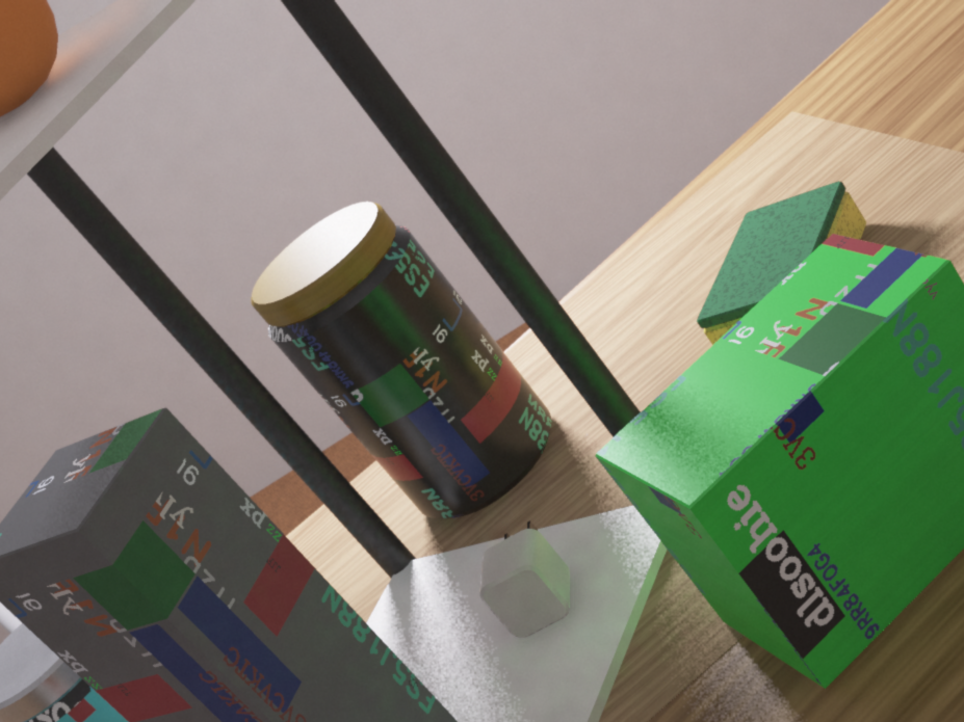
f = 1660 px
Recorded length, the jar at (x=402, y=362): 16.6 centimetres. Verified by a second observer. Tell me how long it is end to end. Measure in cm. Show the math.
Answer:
Actual span ~ 16.6 cm (as stated)
Answer: 16.6 cm
